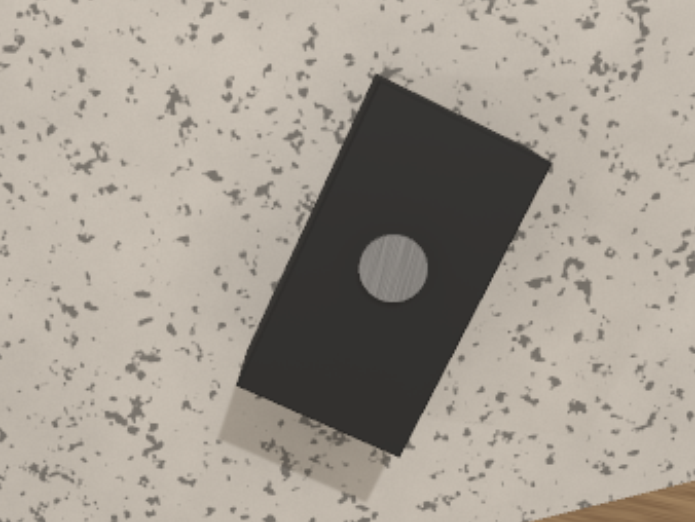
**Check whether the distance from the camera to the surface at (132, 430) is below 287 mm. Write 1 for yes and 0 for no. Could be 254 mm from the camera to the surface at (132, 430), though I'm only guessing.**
0

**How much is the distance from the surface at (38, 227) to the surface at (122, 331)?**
40 mm

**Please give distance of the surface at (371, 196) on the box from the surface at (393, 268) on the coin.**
20 mm

